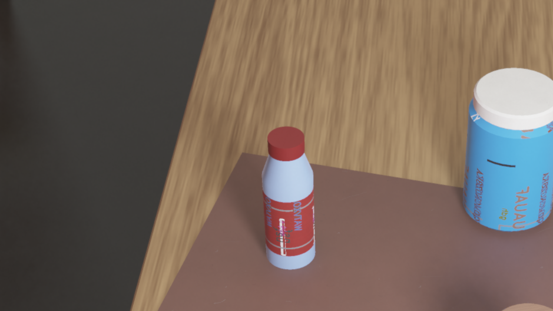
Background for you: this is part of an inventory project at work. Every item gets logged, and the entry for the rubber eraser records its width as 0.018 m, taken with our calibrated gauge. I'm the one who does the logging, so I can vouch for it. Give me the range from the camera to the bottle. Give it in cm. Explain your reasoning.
Physical size ≈ 4.2 cm
Opposite edges: (263, 198), (313, 197)
Apparent size = √((313 - 263)² + (198 - 197)²) = 50 px
Focal length ≈ 1330 px
Depth = focal length × physical size / apparent size = 1330 × 4.2 / 50 = 111.7 cm
